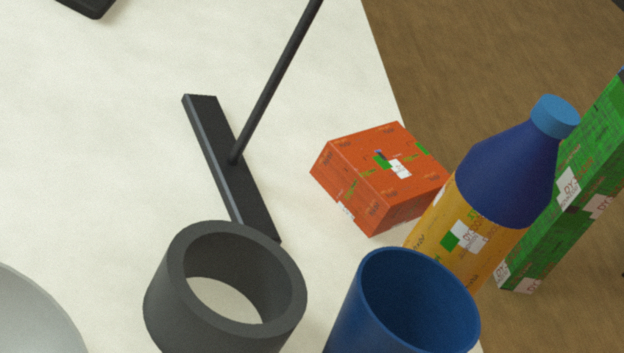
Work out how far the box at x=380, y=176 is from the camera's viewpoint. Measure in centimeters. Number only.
82.3
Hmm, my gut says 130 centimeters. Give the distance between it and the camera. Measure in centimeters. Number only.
82.3
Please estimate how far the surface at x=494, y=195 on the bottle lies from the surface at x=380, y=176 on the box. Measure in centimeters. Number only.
15.6
